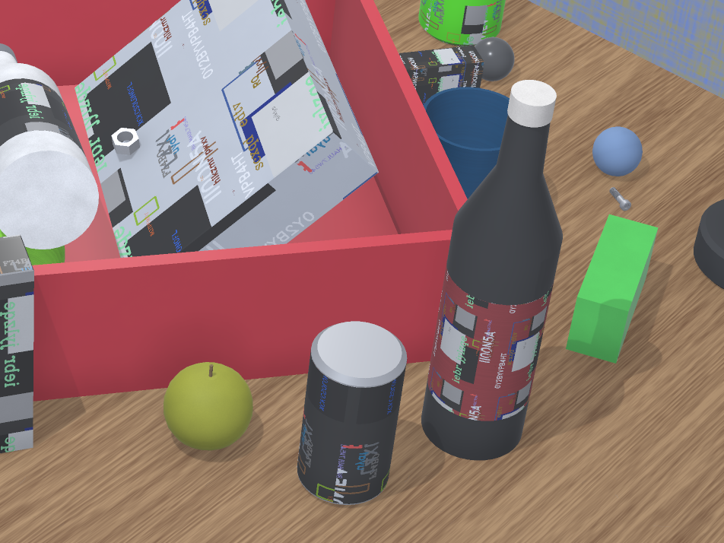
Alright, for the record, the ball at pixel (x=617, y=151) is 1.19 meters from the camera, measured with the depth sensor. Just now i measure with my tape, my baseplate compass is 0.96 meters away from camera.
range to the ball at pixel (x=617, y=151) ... 1.19 meters
